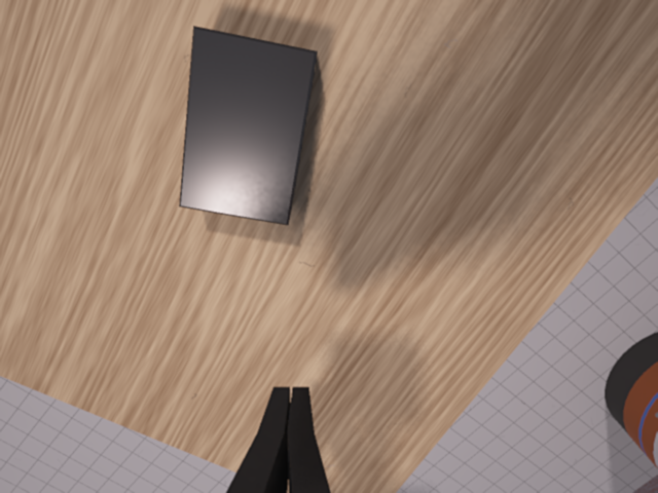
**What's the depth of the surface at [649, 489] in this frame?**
1.25 m

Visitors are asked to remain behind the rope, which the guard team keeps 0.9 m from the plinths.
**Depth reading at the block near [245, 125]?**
0.15 m

